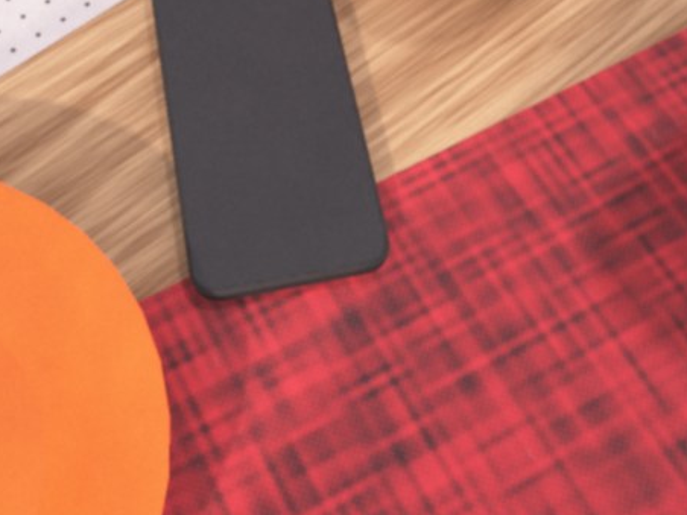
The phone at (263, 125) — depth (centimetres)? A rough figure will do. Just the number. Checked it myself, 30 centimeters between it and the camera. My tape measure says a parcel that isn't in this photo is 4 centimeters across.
30
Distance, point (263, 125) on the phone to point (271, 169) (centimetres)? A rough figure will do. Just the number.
2
